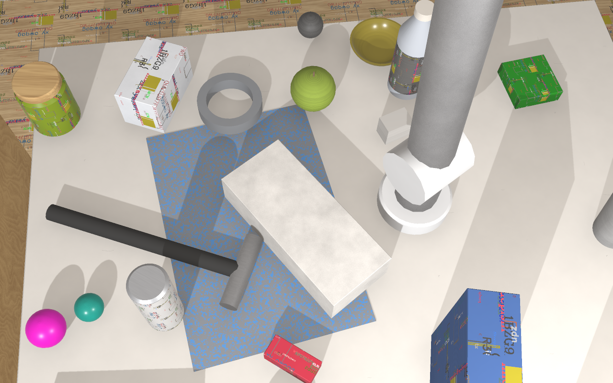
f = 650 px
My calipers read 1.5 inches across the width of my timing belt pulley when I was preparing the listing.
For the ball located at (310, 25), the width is 1.7 inches.
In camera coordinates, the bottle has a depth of 38.9 inches.
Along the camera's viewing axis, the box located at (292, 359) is 34.1 inches out.
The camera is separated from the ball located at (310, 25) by 43.8 inches.
